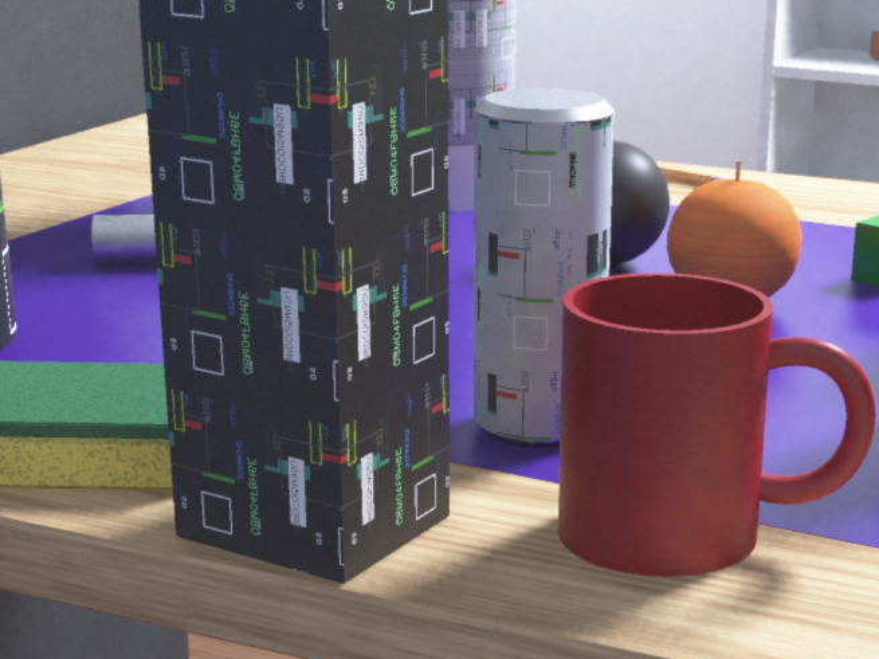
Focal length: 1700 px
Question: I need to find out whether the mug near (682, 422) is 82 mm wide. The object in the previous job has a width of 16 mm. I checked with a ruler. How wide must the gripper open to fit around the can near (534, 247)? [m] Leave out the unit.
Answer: 0.052

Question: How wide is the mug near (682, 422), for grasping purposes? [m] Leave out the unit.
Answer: 0.105

